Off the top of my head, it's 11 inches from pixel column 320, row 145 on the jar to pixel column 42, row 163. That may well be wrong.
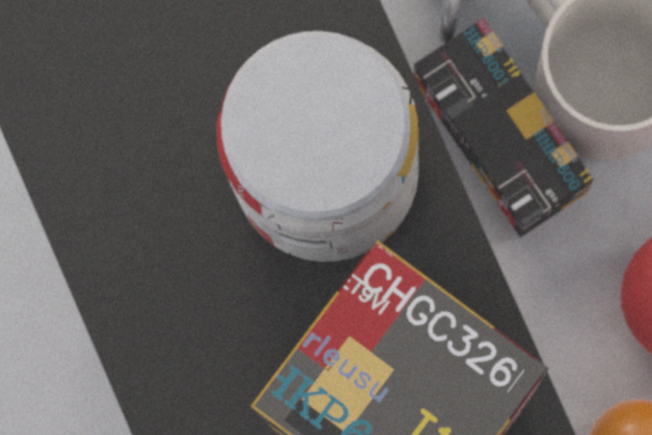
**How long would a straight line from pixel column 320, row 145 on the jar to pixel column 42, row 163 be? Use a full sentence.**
Pixel column 320, row 145 on the jar and pixel column 42, row 163 are 6.8 inches apart.

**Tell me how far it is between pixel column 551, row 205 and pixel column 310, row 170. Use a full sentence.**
From pixel column 551, row 205 to pixel column 310, row 170 it is 24.7 inches.

